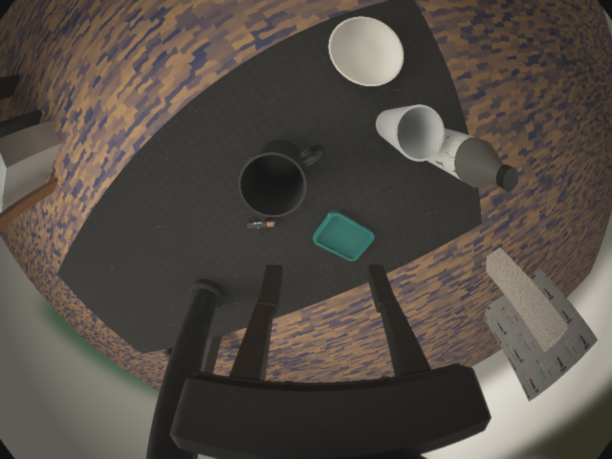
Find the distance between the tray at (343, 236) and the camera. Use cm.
around 44.9 centimetres
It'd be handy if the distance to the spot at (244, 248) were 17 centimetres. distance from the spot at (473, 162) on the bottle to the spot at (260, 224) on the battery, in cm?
around 35.7 centimetres
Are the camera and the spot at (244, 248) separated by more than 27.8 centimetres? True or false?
true
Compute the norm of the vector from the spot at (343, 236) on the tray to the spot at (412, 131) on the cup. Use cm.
around 23.5 centimetres
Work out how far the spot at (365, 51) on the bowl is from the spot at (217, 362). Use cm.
around 281.2 centimetres
